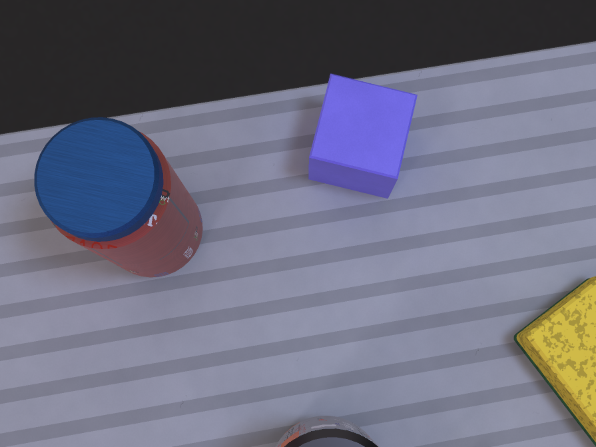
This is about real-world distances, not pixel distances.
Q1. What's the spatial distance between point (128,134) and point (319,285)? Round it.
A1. 7 inches

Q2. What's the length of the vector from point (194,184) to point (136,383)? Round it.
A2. 5 inches

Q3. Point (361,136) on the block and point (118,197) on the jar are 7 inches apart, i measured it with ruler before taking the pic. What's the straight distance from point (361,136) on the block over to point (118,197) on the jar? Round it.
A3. 7 inches

